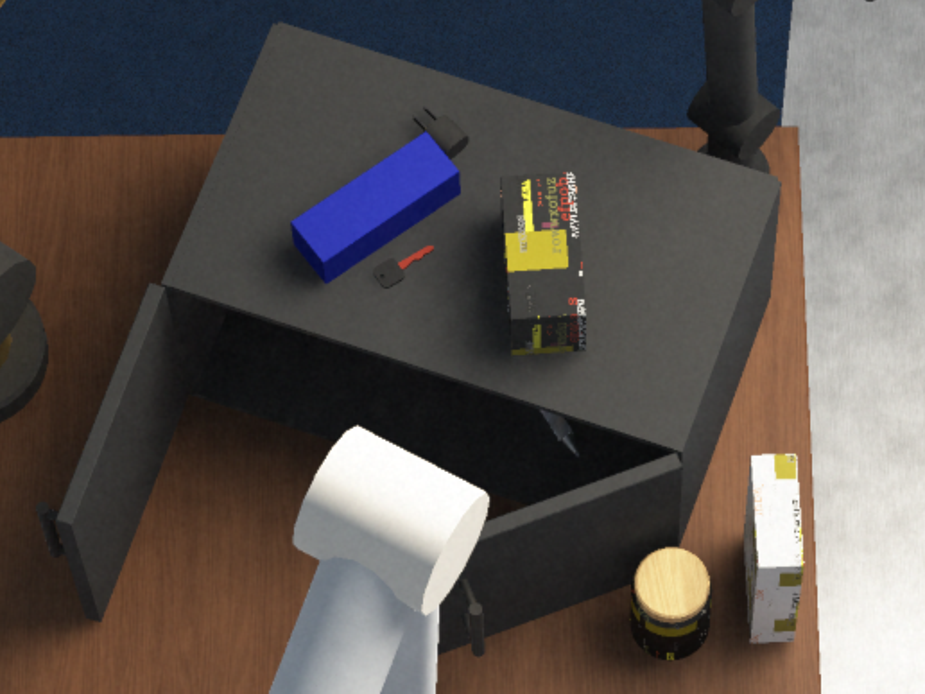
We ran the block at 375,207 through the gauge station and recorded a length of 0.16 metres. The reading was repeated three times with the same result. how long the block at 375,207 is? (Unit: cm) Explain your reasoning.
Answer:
Actual span ≈ 16.0 cm (given)
So the length is 16.0 cm.
